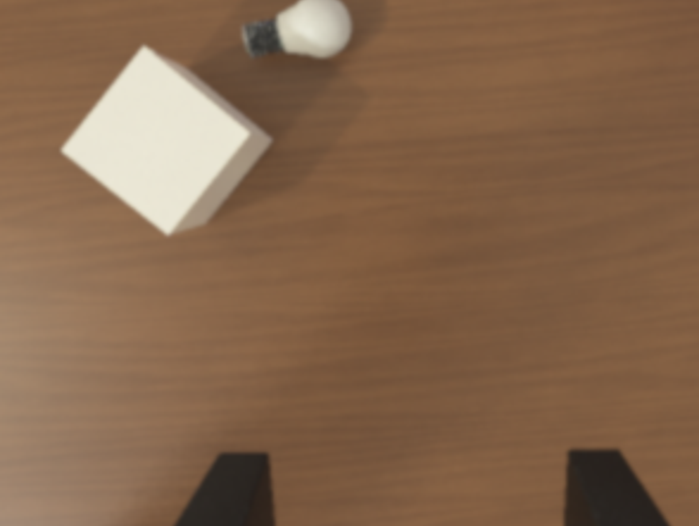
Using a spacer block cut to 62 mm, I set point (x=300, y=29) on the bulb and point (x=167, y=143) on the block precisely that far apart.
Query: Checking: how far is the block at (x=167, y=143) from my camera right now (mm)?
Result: 202 mm
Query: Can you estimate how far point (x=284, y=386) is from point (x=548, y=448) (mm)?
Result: 112 mm
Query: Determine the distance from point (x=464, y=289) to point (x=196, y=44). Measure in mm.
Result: 142 mm
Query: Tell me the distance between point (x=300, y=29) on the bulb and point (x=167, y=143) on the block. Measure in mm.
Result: 62 mm
